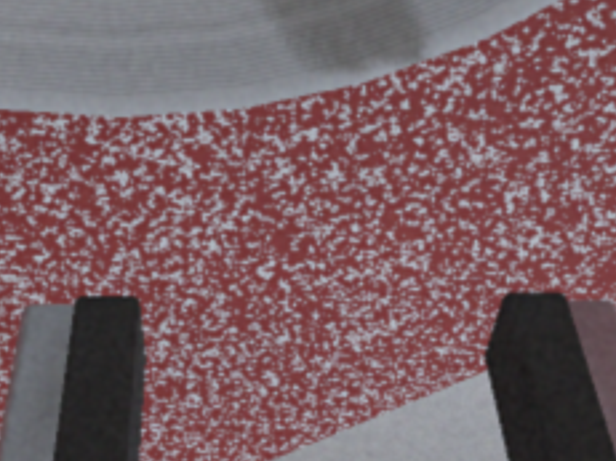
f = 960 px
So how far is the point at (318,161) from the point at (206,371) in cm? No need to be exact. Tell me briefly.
My estimate is 6 cm.
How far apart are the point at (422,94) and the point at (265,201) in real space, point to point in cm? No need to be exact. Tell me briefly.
Approximately 3 cm.
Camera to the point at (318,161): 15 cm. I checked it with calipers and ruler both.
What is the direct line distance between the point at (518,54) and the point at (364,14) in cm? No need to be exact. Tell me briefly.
4 cm
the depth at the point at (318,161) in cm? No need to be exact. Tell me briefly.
It's 15 cm away.
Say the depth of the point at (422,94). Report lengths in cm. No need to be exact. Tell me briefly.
That's 14 cm.
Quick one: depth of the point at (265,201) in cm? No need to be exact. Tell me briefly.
16 cm.
